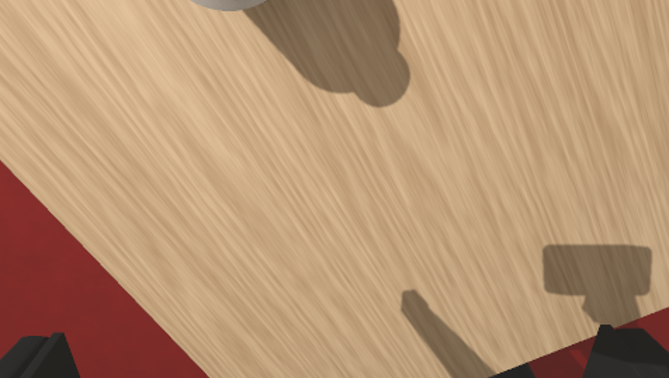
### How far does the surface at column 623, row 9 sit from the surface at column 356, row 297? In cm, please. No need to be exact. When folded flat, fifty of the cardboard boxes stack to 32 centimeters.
23 centimeters

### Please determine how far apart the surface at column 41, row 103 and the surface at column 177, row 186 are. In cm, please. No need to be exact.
9 centimeters

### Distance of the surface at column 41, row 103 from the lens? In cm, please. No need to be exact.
27 centimeters

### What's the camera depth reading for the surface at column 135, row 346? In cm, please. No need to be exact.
121 centimeters

